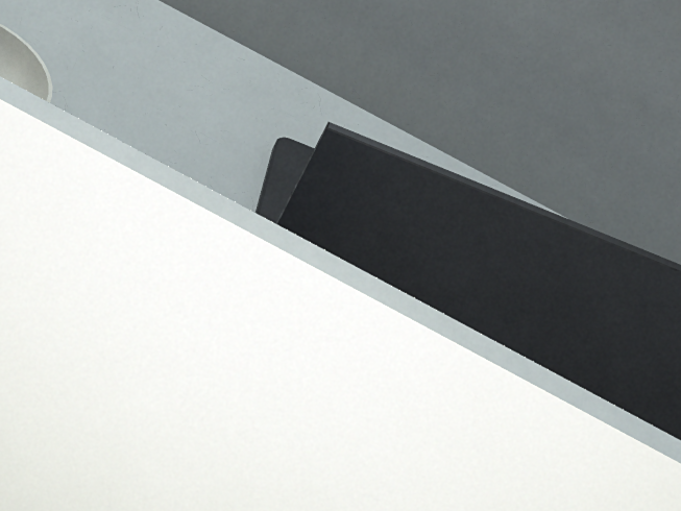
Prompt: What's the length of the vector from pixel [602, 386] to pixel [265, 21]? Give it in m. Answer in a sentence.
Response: My estimate is 0.56 m.

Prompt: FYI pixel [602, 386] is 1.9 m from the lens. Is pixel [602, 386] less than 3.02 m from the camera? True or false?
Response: True

